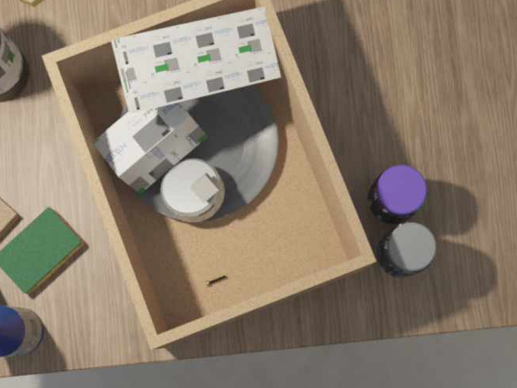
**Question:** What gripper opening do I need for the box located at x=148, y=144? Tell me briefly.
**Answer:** Roughly 0.12 m.

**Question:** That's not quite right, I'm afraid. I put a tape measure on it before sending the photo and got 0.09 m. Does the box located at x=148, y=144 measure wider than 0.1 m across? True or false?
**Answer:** False.

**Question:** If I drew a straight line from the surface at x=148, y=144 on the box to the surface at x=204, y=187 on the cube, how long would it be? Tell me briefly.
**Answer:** 0.07 m

